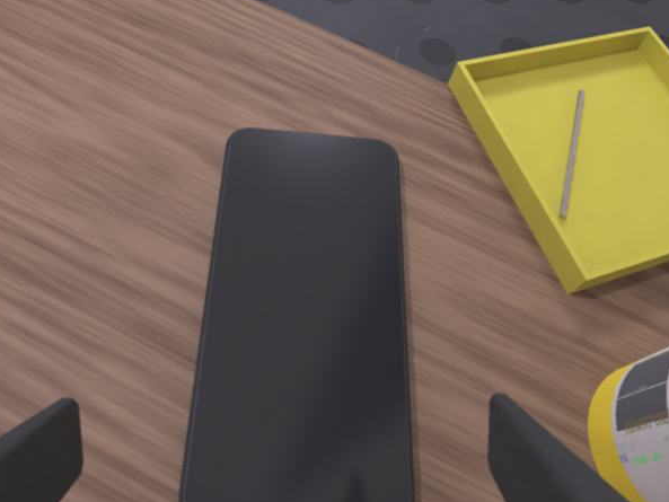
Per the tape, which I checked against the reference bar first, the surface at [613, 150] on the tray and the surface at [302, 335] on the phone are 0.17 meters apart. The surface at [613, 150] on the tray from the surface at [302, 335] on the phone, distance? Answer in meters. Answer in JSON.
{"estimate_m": 0.17}
